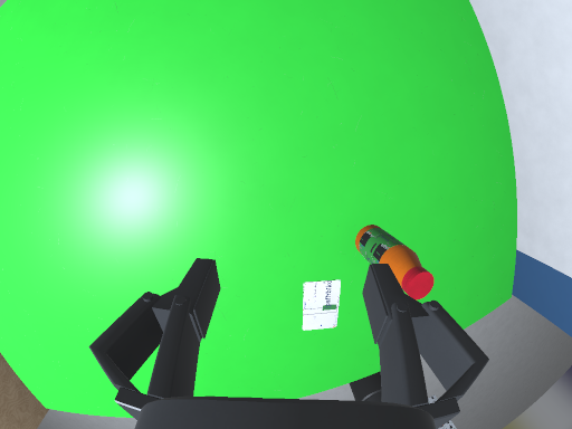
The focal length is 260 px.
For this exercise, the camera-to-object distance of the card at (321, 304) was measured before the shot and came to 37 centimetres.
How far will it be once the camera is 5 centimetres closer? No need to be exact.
It works out to 32 centimetres.
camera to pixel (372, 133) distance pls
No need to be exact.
The camera is 32 centimetres from pixel (372, 133).
